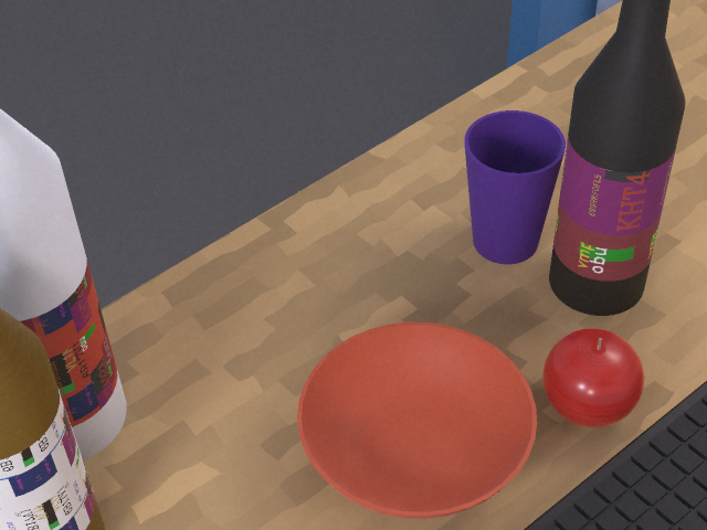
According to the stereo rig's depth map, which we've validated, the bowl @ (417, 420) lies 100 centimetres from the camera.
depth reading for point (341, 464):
96 centimetres
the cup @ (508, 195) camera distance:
105.1 centimetres
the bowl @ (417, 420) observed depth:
100 centimetres
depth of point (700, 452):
95.2 centimetres
